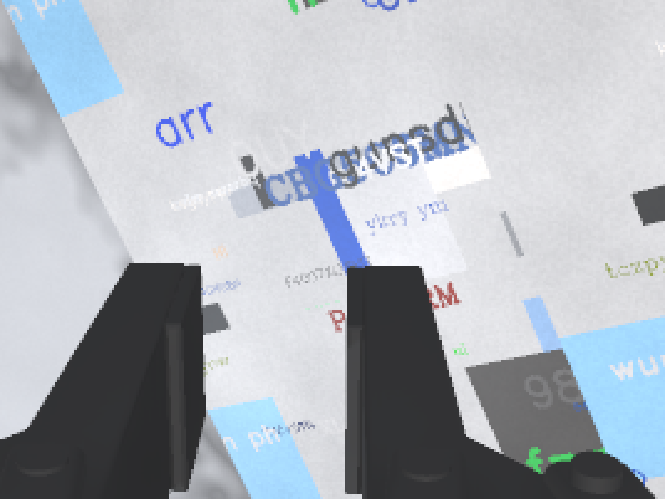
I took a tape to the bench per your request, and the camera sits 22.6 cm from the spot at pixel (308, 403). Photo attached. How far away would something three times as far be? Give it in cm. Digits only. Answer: 67.8
